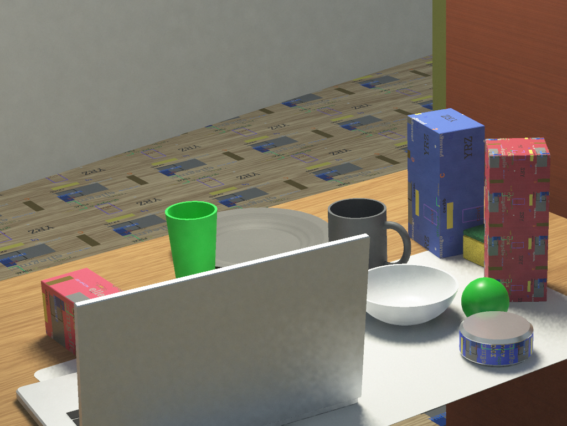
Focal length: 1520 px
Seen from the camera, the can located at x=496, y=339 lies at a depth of 172 cm.
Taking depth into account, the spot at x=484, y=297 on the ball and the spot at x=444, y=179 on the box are 24 cm apart.
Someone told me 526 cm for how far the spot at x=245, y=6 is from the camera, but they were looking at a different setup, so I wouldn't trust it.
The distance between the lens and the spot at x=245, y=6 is 543 cm.
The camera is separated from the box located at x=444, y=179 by 199 cm.
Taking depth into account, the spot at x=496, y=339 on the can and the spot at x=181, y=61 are 367 cm apart.
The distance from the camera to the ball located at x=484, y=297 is 180 cm.
